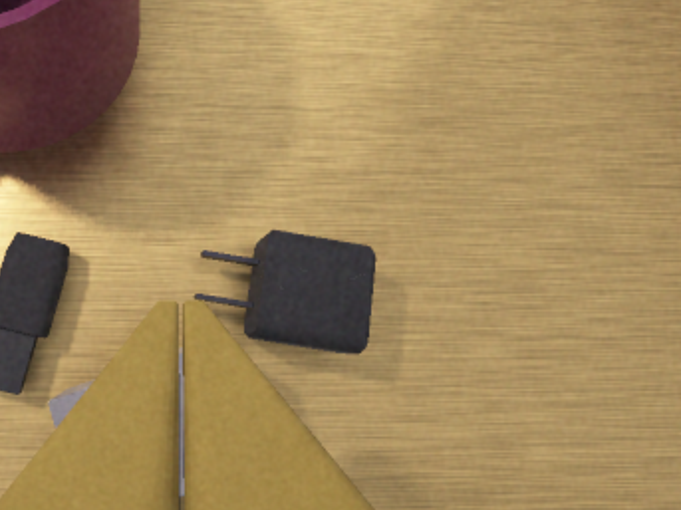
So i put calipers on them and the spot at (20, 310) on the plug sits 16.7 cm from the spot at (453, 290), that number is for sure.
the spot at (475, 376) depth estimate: 28.5 cm
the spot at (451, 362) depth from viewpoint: 28.3 cm
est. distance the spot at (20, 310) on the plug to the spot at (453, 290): 16.7 cm
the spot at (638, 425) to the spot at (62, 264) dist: 22.9 cm
